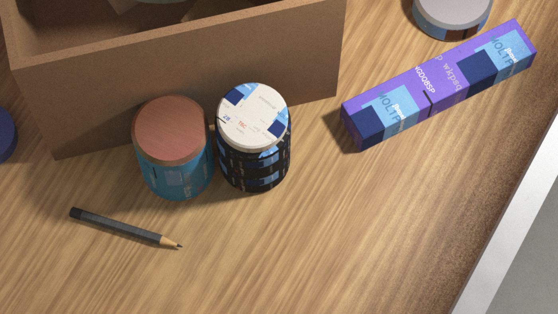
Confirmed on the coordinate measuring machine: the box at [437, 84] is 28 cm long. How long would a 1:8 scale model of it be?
3.5 cm
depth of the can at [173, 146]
approximately 149.1 cm
